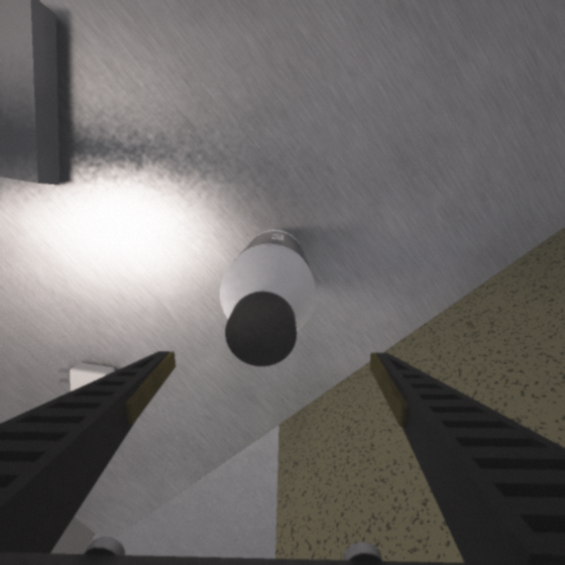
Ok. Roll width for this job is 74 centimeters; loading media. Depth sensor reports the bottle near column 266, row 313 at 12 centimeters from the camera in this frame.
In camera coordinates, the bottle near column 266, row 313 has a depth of 12 centimeters.
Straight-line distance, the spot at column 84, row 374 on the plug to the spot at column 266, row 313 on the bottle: 29 centimeters.
